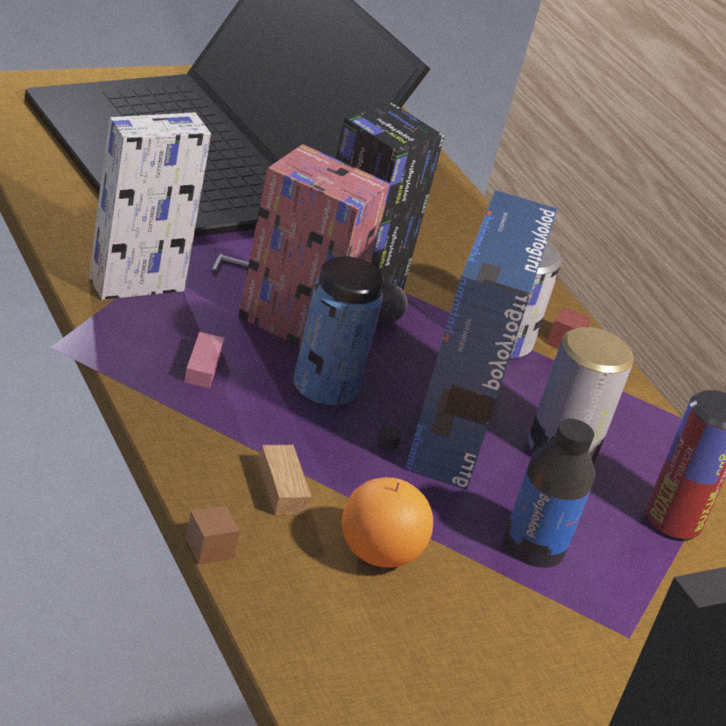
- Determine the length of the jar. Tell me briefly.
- It comes to about 0.14 m.
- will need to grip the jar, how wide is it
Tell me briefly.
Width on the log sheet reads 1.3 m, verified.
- Roughly 0.06 m. The 1.3 m figure must have the wrong number or unit.
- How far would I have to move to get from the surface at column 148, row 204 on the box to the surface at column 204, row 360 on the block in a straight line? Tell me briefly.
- ~0.16 m
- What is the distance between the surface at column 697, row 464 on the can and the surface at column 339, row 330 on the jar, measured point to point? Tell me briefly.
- Close to 0.33 m.
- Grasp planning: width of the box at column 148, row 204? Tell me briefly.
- Around 0.09 m across.
